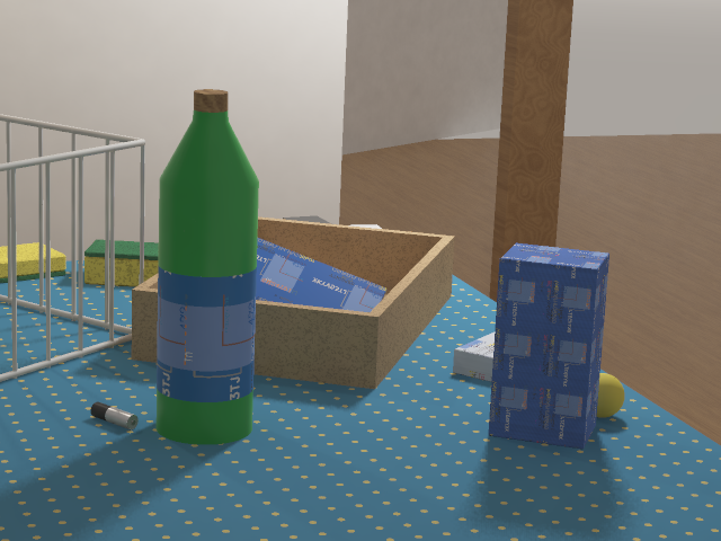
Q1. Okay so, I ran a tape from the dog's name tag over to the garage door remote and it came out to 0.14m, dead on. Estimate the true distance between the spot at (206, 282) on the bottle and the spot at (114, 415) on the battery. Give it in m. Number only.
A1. 0.17

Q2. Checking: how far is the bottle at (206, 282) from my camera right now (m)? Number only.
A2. 1.47

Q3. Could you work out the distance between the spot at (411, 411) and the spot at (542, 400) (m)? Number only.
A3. 0.14

